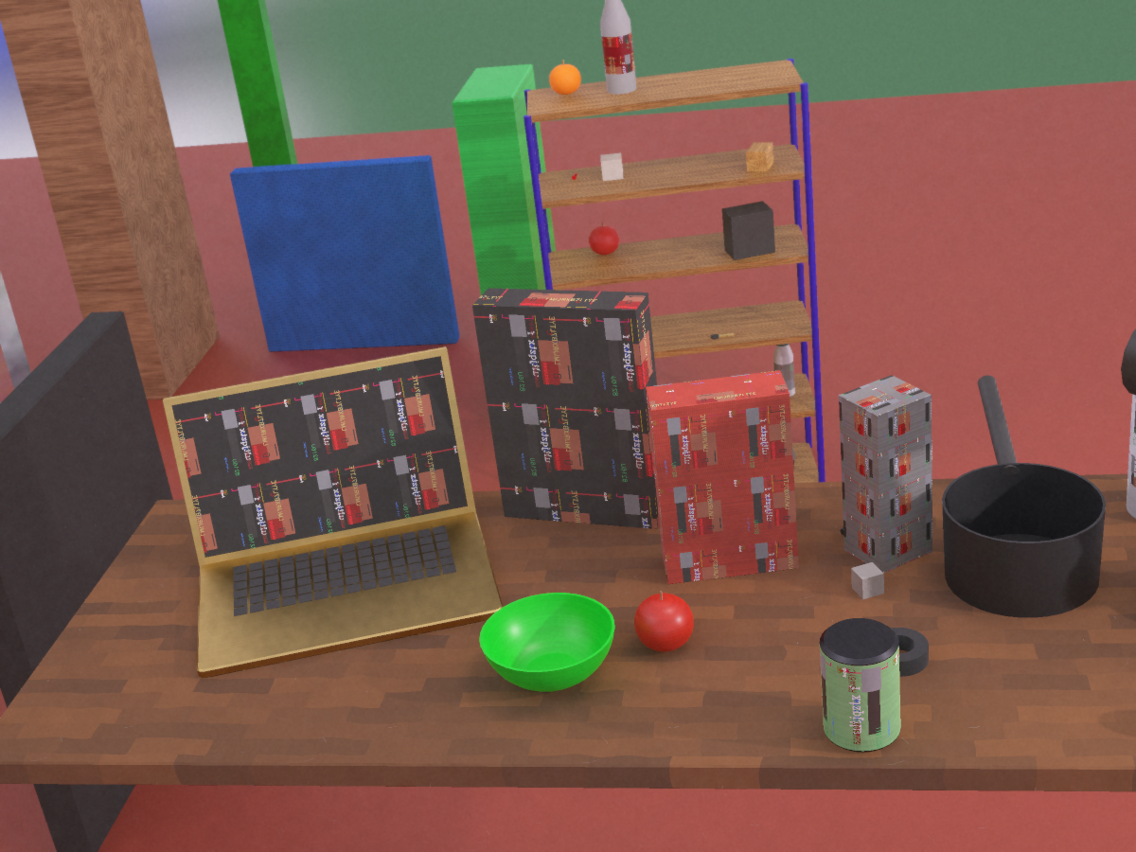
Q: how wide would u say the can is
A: 0.07m
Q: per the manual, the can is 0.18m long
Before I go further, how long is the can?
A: 0.18m
